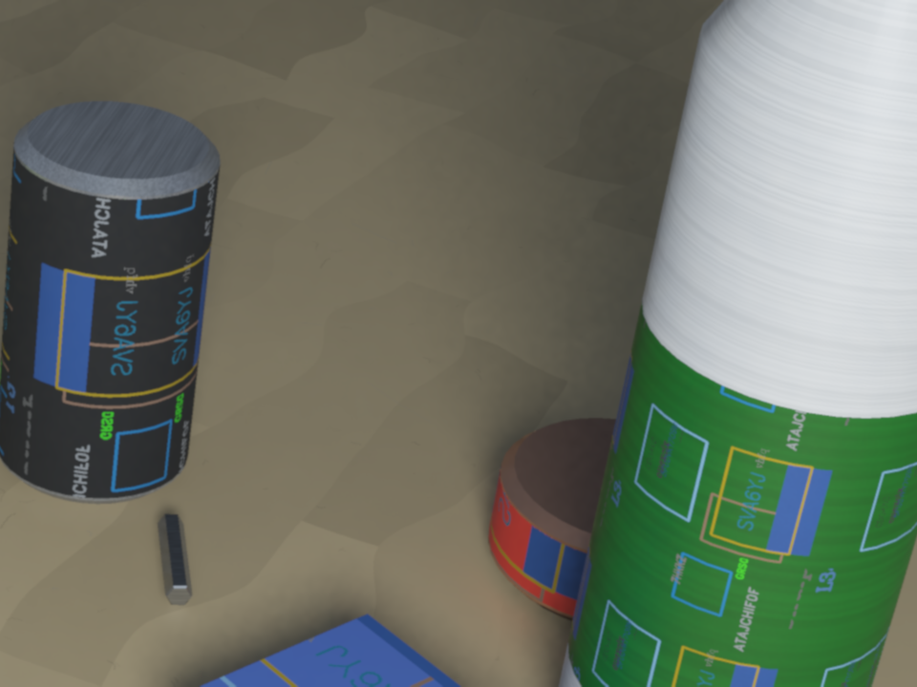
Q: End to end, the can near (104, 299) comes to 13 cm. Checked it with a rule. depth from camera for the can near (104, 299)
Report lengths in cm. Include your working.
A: Actual size: about 13.0 cm (as stated)
Endpoints: (95, 503), (119, 102)
Size in the image = sqrt((119 - 95)^2 + (503 - 102)^2) = 402 px
Focal length: about 2290 px
Distance from the camera = focal length * actual size / size in the image = 2290 * 13.0 / 402 = 74.1 cm
